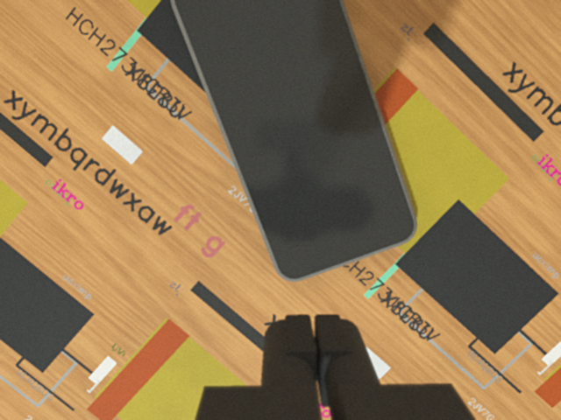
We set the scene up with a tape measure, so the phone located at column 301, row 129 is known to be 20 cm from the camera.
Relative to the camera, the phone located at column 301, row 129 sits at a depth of 20 cm.
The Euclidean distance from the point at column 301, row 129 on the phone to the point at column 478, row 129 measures 8.1 cm.
